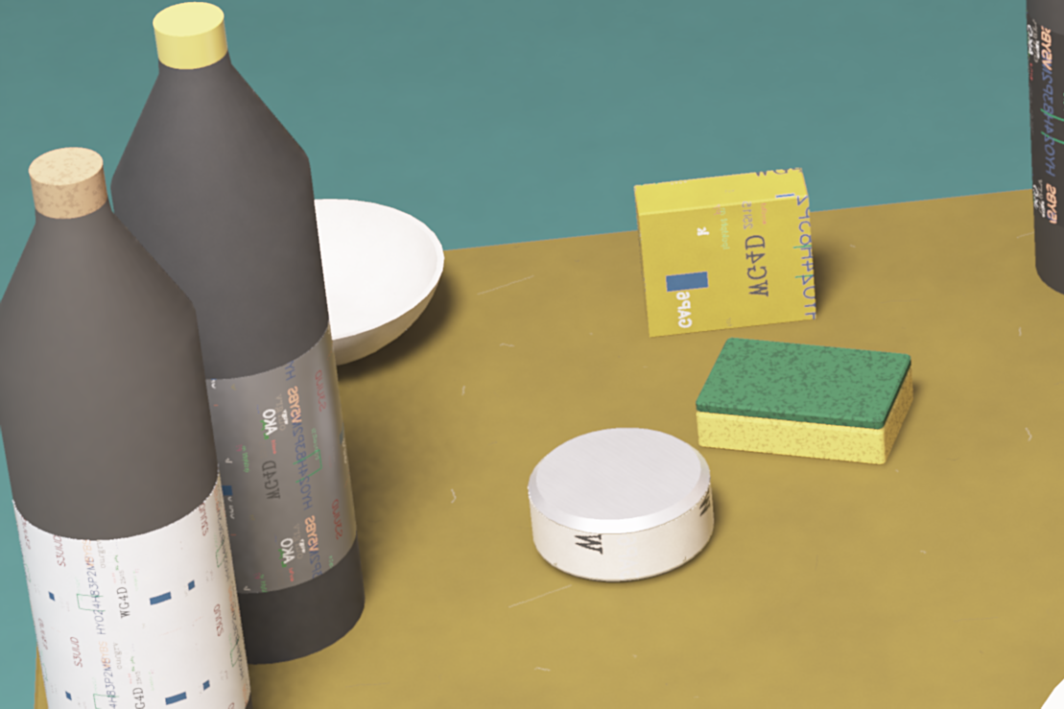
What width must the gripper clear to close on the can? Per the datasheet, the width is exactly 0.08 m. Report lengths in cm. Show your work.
Actual span ≈ 8.0 cm (from the question)
There's nothing to calculate: the width is 8.0 cm.
